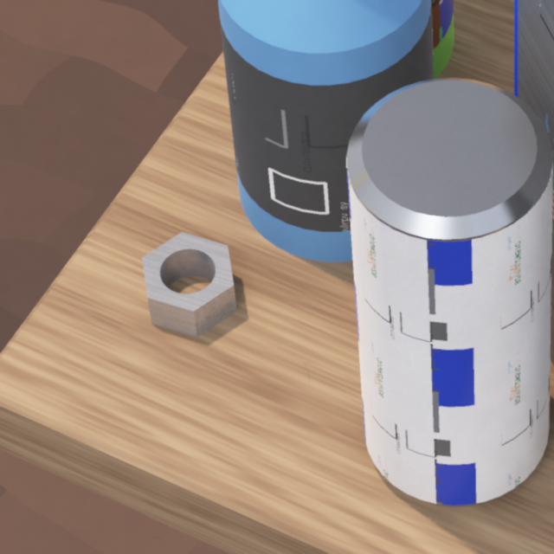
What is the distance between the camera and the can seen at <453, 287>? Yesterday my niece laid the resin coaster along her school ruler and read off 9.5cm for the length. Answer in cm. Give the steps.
Physical size ~ 5.2 cm
Endpoints: (356, 296), (550, 288)
Apparent size = sqrt((550 - 356)**2 + (296 - 288)**2) = 194 px
Focal length ~ 3260 px
Distance = focal length * physical size / apparent size = 3260 * 5.2 / 194 = 87.4 cm
